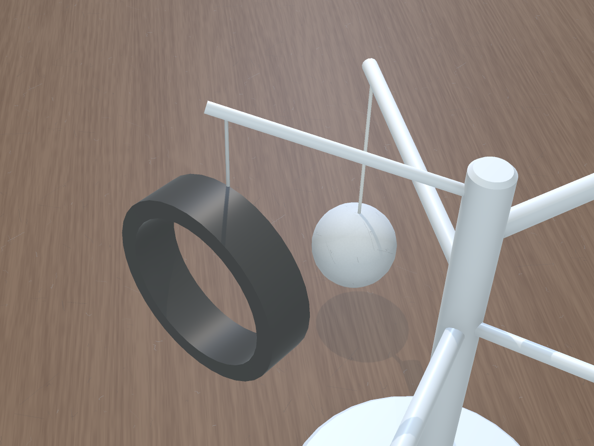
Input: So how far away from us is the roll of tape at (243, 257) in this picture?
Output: 15 inches.
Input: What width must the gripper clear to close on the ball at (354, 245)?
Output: 2 inches.
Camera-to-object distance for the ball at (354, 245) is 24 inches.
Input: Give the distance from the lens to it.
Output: 24 inches.
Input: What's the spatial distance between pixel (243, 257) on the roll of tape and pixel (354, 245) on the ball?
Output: 9 inches.
